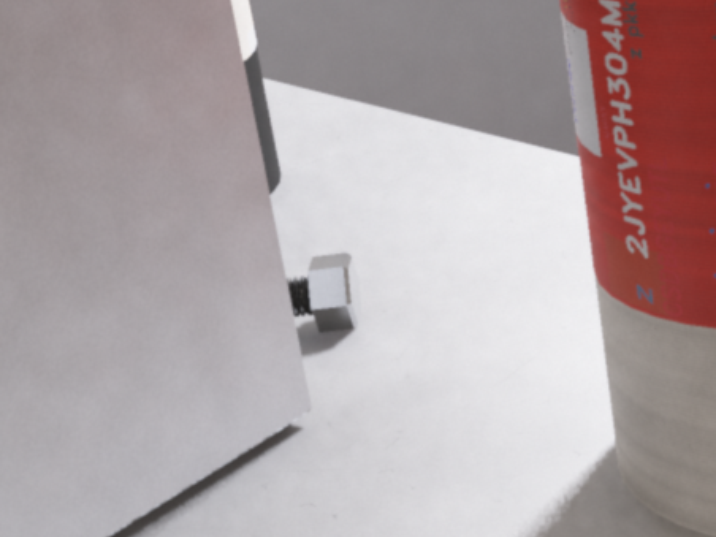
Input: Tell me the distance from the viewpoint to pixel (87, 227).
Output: around 0.33 m
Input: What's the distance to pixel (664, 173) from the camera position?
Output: around 0.289 m
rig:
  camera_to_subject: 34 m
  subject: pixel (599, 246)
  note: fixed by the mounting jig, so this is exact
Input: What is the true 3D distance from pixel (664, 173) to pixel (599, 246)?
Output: around 0.028 m
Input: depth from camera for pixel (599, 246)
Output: About 0.314 m, going by the photo. Is 34 m a typo?
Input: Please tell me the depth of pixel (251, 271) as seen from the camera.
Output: around 0.361 m
